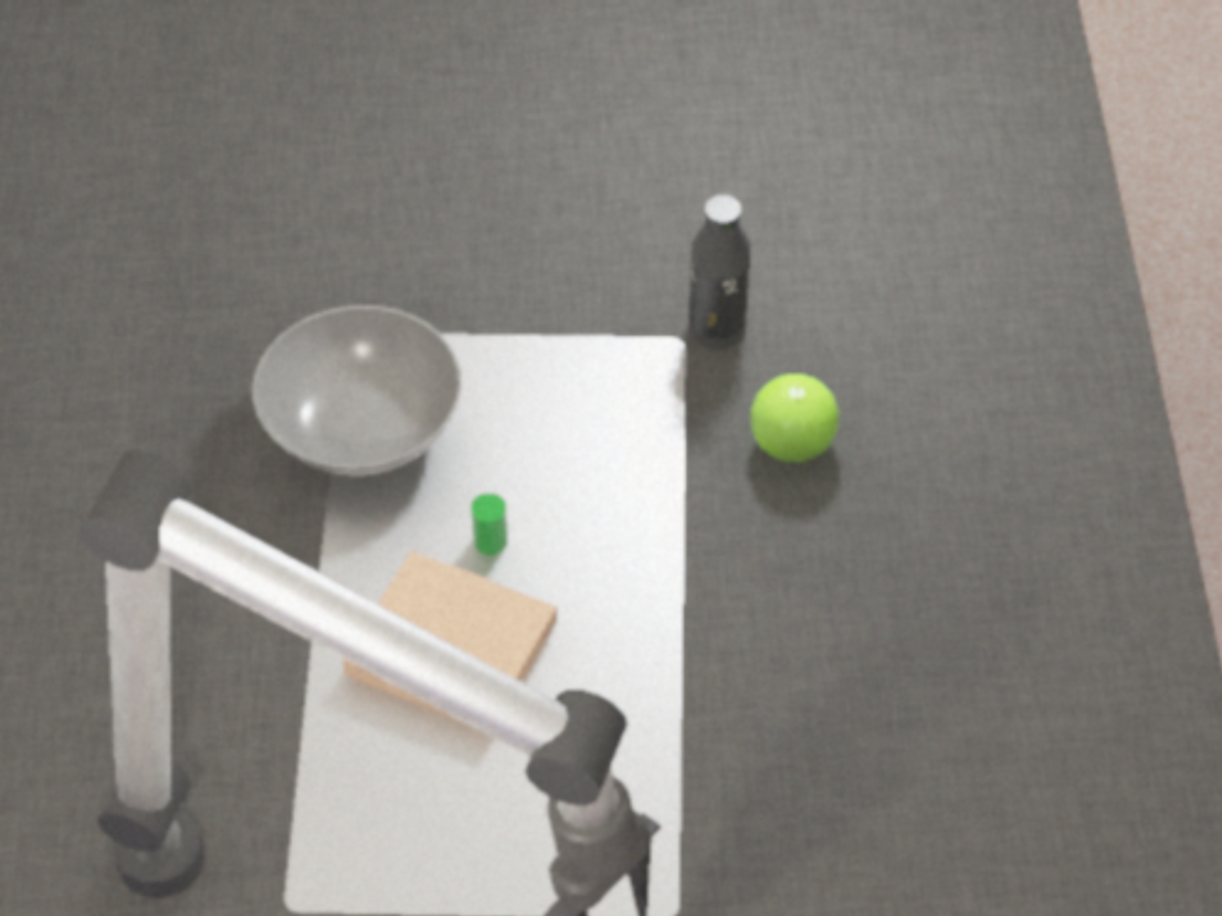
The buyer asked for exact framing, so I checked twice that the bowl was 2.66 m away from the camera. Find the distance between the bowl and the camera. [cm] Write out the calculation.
Distance from the camera = 266.0 cm (given)
So the depth is 266.0 cm.
